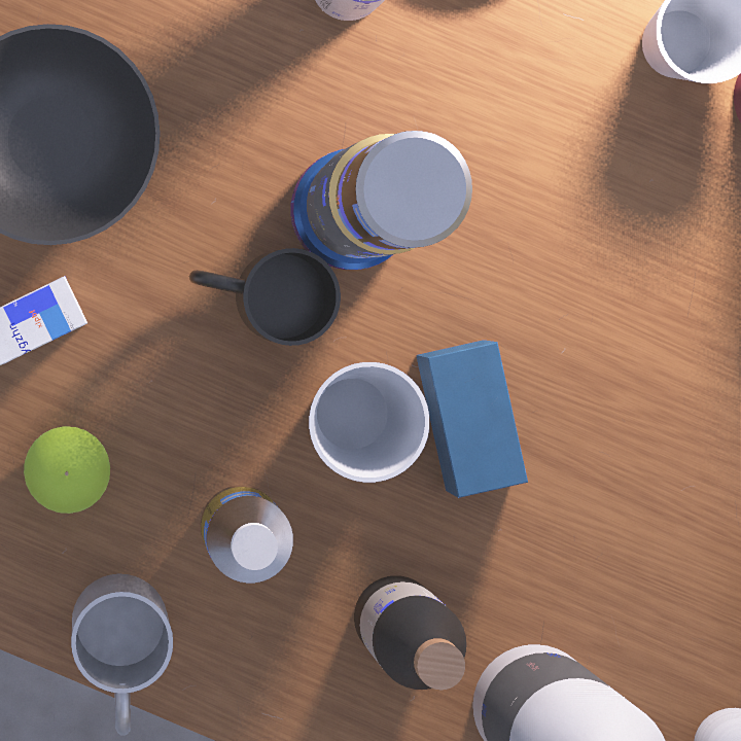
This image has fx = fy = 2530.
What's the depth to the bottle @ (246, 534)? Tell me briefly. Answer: 1.66 m.
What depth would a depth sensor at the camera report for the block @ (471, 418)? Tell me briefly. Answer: I'd say 1.75 m.
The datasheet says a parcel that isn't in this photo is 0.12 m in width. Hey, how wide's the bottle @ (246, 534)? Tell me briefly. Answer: That'd be about 0.06 m.
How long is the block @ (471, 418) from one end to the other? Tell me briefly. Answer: Around 0.1 m, longest side.
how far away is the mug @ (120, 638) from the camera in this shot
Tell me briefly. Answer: Approximately 1.81 m.
